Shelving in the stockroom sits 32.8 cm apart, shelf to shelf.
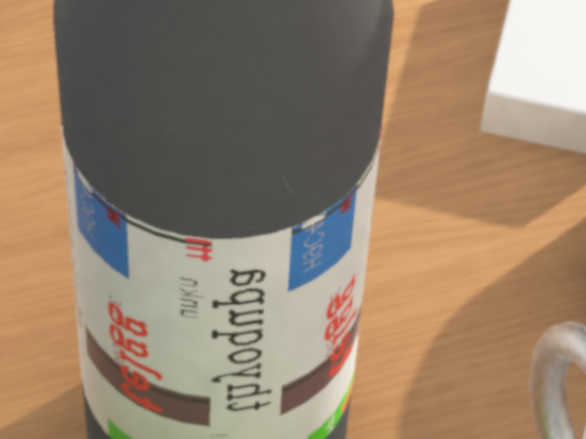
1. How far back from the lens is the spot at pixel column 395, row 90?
Along the camera's viewing axis, the spot at pixel column 395, row 90 is 68.8 cm out.
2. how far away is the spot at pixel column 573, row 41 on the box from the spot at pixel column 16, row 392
A straight line from the spot at pixel column 573, row 41 on the box to the spot at pixel column 16, row 392 would be 21.6 cm long.
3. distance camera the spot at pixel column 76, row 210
Along the camera's viewing axis, the spot at pixel column 76, row 210 is 49 cm out.
